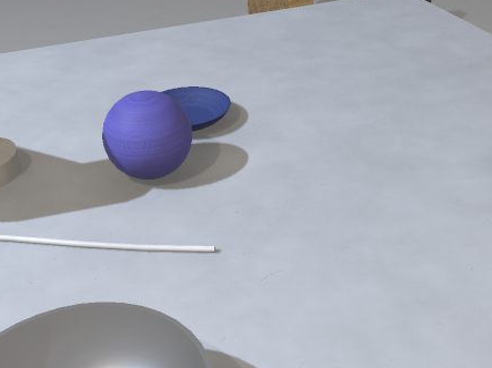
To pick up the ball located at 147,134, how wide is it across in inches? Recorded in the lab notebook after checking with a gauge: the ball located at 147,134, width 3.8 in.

3.8 in

